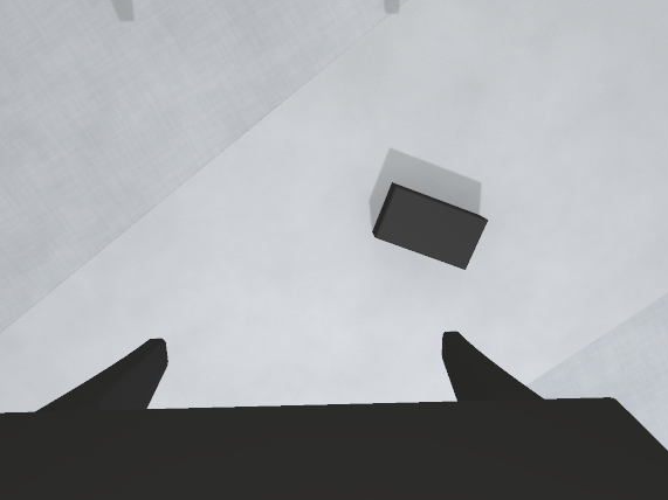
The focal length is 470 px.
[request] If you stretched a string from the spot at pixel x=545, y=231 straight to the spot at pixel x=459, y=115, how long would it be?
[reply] 0.08 m
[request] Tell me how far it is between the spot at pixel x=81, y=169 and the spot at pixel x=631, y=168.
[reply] 0.288 m
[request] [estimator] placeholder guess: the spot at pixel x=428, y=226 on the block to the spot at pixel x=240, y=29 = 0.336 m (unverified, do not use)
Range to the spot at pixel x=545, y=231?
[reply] 0.259 m
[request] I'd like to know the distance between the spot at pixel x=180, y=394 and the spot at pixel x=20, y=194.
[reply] 0.139 m
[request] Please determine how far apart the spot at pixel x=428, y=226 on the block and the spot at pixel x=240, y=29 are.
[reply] 0.133 m
